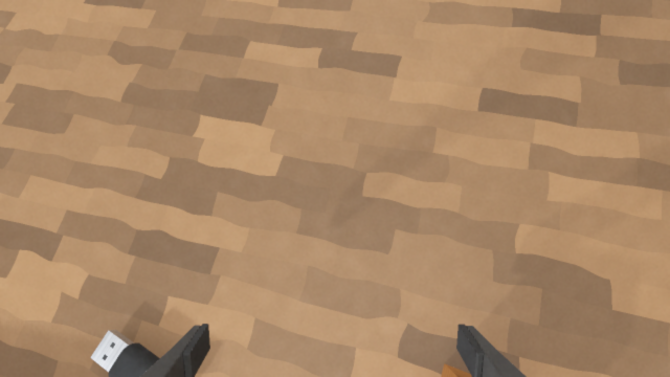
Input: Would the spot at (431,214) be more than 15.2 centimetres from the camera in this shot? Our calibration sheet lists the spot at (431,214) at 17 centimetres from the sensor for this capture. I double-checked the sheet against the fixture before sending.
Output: Yep.
